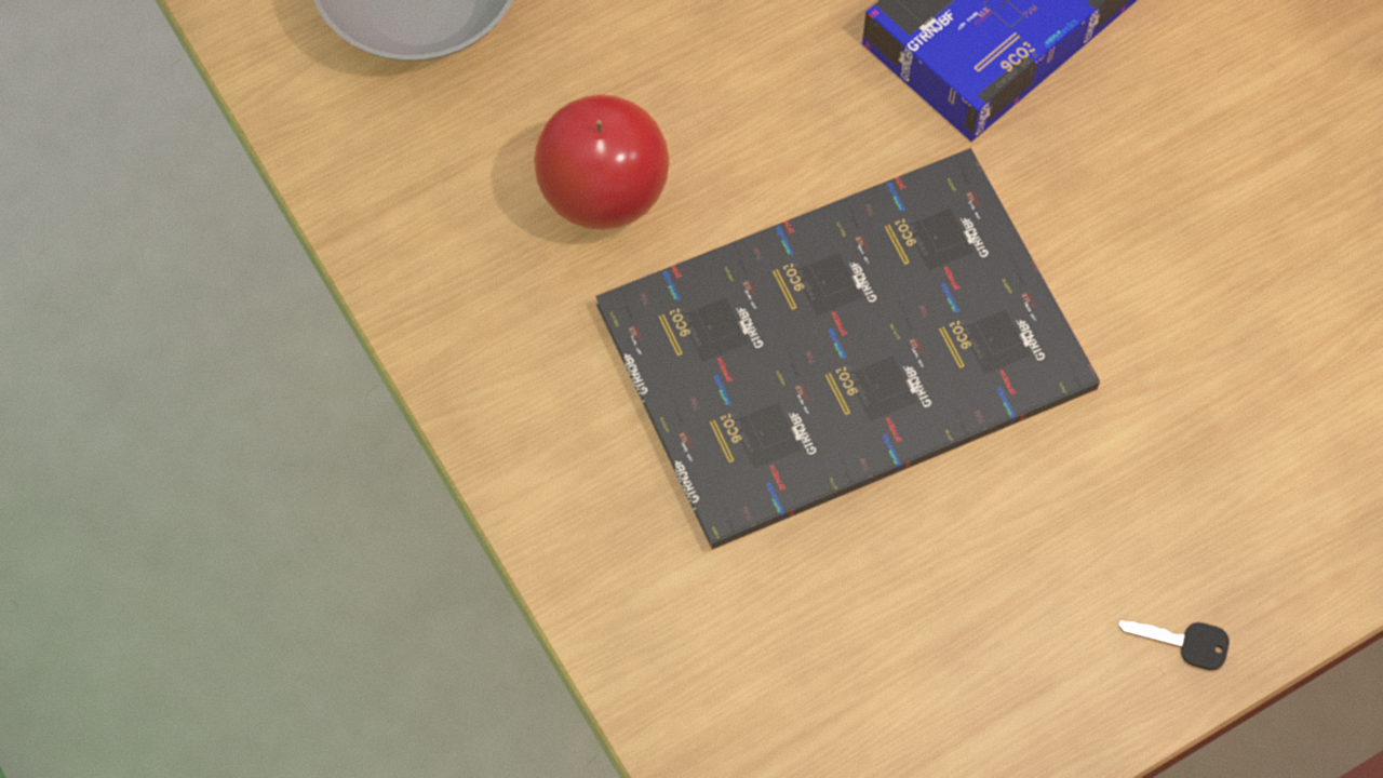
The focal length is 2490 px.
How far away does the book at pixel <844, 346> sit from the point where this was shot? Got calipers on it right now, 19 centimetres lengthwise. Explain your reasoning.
Real size = 19.0 cm (from the question)
Edge pixels: (652, 423), (1035, 264)
Apparent size = sqrt((1035 - 652)^2 + (423 - 264)^2) = 415 px
Depth = focal length * real size / apparent size = 2490 * 19.0 / 415 = 114.0 cm
